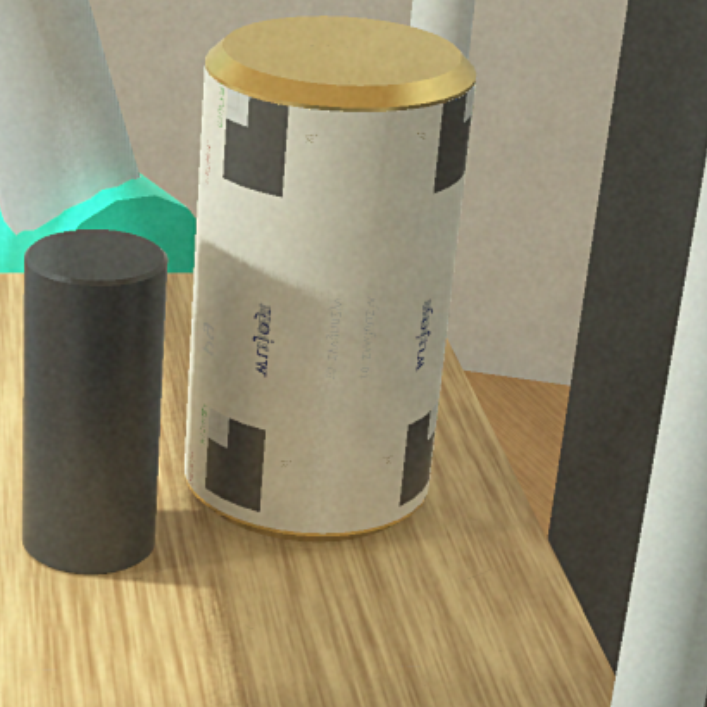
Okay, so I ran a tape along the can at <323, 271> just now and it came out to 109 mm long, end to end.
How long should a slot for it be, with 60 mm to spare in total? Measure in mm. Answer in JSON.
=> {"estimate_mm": 169}
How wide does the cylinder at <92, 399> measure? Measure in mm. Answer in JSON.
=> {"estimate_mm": 28}
